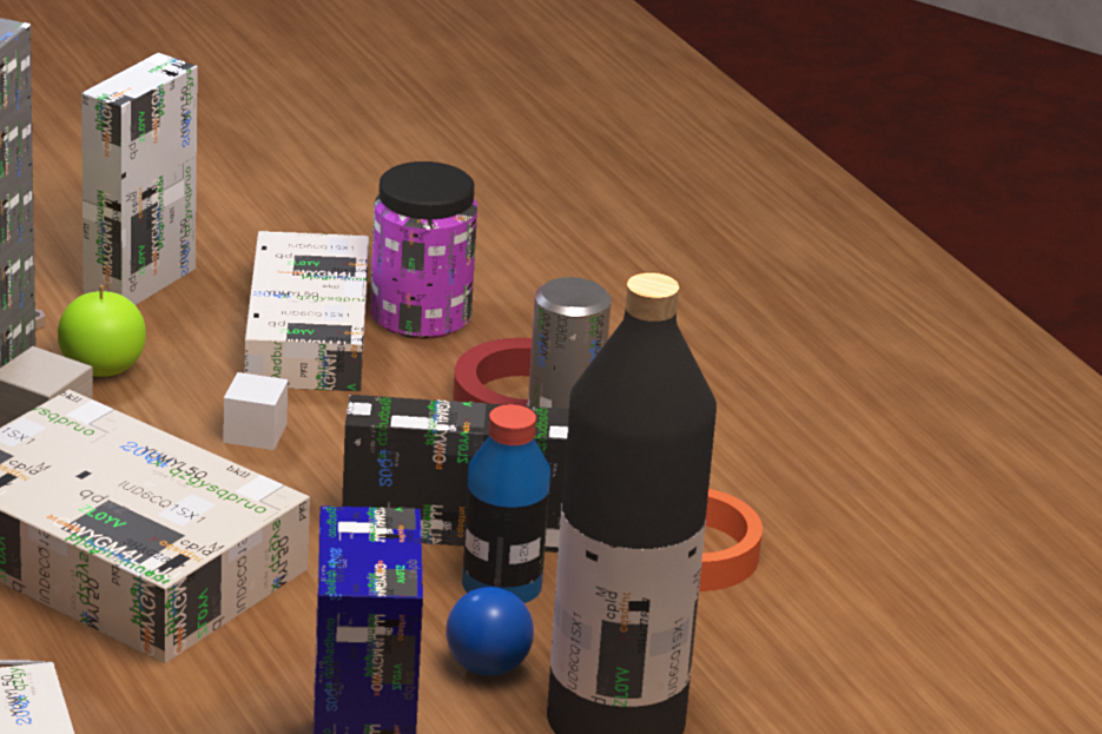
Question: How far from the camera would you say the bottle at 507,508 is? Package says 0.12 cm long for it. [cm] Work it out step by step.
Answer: 0.12 cm can't be right, so I'll go by the picture.
Real size ≈ 12.4 cm
Endpoints: (501, 588), (513, 405)
Size in the image = √((513 − 501)² + (588 − 405)²) = 183 px
Focal length ≈ 3410 px
Distance from the camera = focal length × real size / size in the image = 3410 × 12.4 / 183 = 231.1 cm
